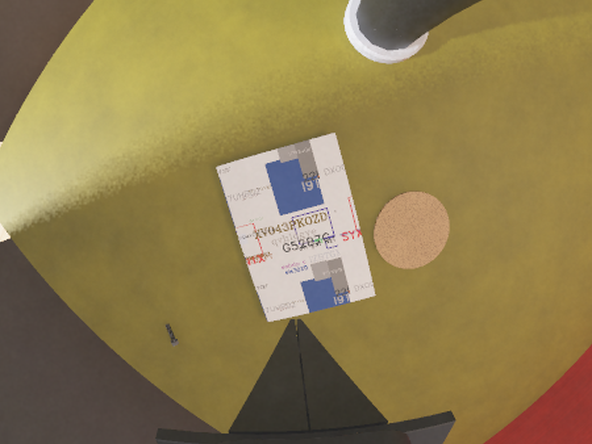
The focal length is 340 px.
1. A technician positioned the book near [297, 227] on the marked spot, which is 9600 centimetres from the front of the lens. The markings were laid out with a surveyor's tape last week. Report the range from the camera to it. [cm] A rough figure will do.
It looks closer to 36 centimetres, so I'd double-check that 9600 centimetres.
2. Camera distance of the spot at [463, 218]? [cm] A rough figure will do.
about 37 centimetres
